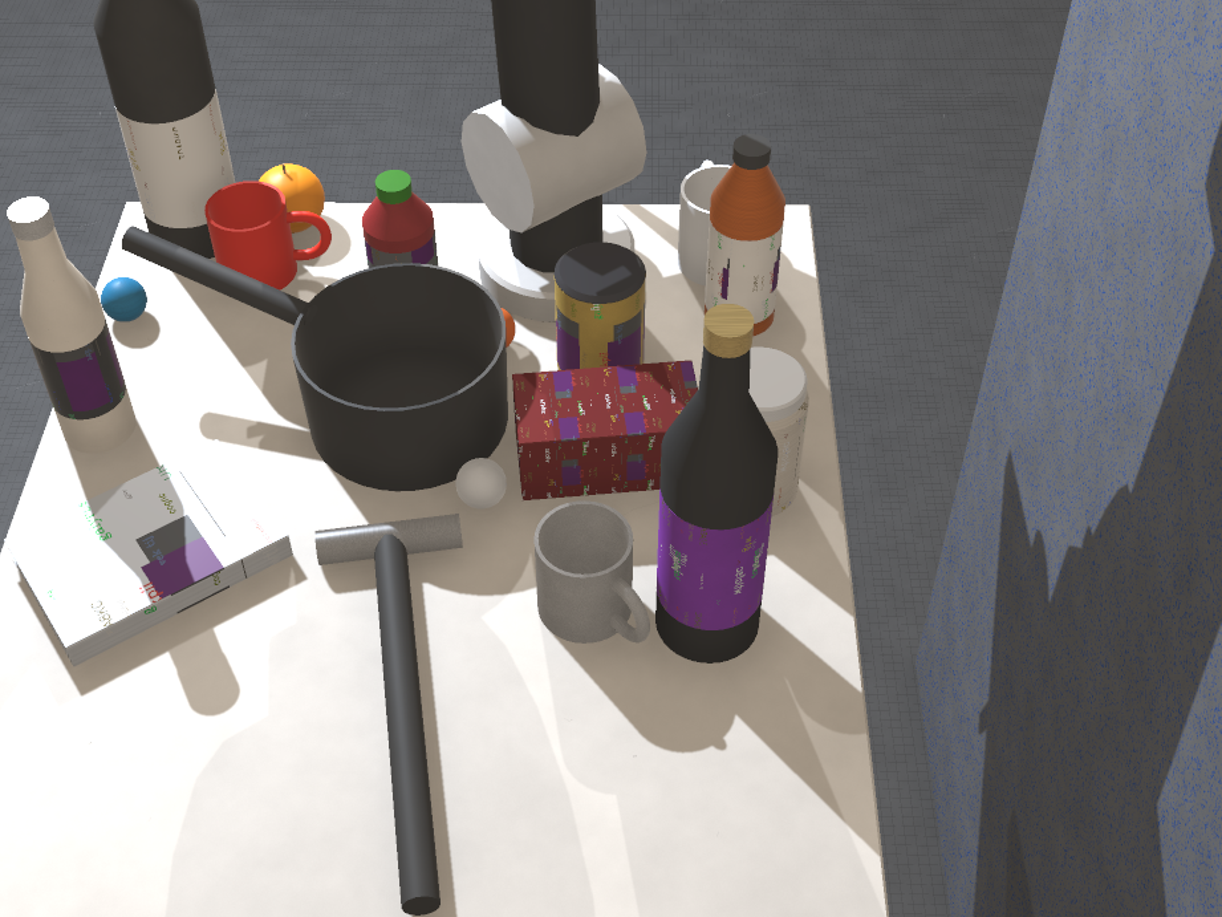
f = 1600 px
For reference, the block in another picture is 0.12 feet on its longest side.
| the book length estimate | 0.6 feet. |
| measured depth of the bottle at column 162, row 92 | 4.4 feet. |
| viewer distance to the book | 4 feet. |
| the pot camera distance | 4.5 feet. |
